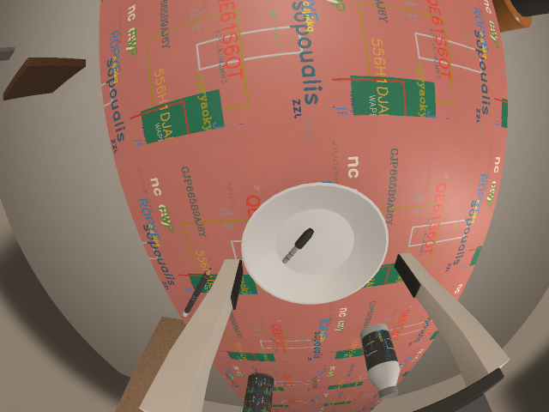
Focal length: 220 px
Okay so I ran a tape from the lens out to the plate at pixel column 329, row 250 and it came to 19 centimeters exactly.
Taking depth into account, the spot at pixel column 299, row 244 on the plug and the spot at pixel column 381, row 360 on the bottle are 18 centimeters apart.
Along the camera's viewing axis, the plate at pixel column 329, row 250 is 19 centimeters out.
